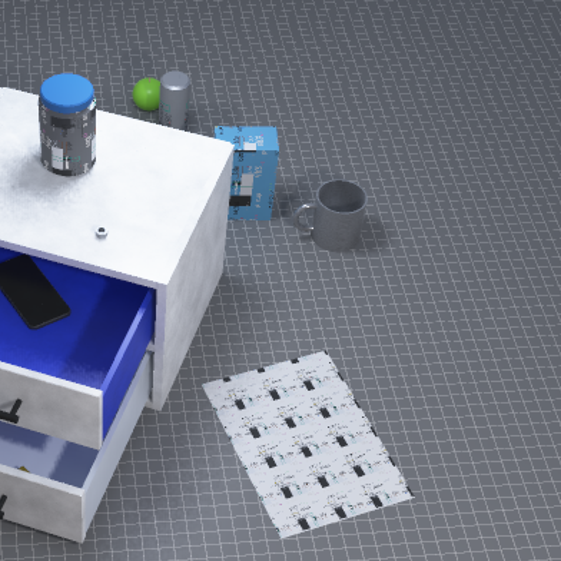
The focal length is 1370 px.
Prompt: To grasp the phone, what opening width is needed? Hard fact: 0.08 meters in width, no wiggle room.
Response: 0.08 meters

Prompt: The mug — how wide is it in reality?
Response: 0.13 meters

